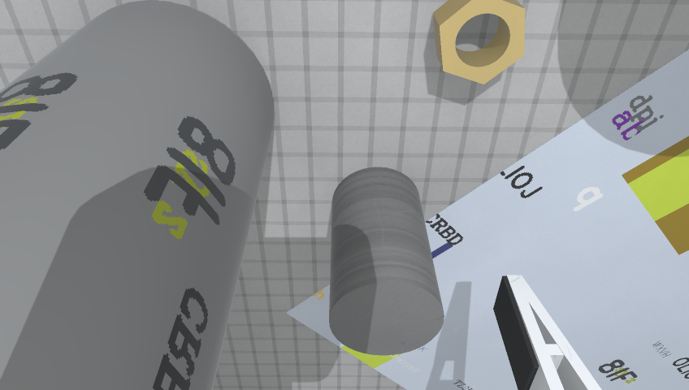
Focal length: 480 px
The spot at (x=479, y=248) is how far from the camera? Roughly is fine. 17 cm
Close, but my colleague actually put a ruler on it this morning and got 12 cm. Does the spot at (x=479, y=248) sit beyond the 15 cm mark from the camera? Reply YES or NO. NO
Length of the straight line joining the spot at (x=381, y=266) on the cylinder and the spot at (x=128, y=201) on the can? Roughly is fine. 5 cm
